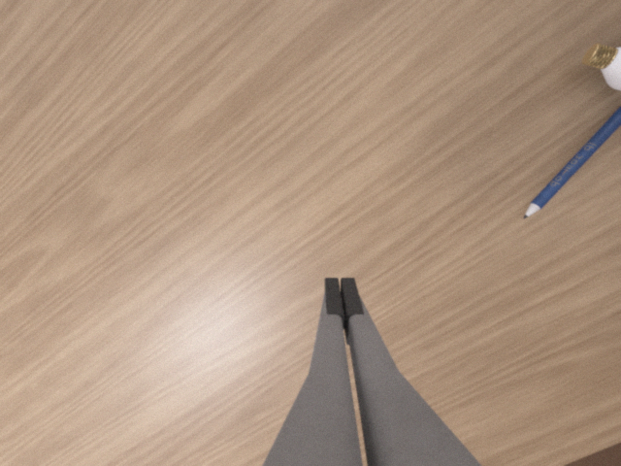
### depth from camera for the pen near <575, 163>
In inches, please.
8

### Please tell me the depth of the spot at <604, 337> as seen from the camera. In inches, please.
8.7

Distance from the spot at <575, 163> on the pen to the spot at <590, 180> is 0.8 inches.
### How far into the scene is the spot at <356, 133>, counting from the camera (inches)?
9.1

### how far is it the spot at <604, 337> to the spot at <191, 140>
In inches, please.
14.1

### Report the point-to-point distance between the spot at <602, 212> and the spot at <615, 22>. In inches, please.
4.9

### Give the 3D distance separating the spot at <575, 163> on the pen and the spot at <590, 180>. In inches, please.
0.8

